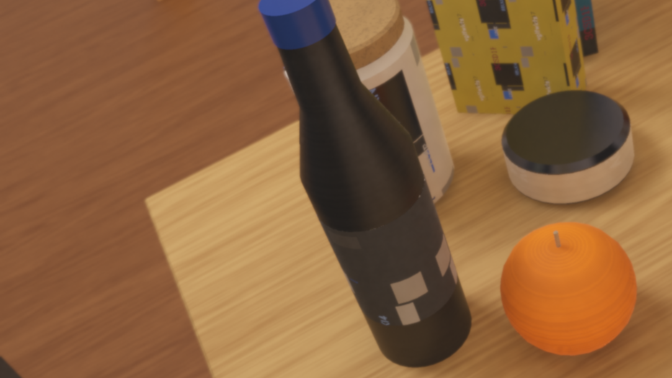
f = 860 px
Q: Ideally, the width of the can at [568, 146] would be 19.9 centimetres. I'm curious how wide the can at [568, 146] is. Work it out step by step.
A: Distance from the camera ≈ 55.9 cm
Edge pixels: (506, 162), (631, 131)
Apparent size = √((631 − 506)² + (162 − 131)²) = 129 px
True size = distance from the camera × apparent size / focal length = 55.9 × 129 / 860 = 8.4 cm
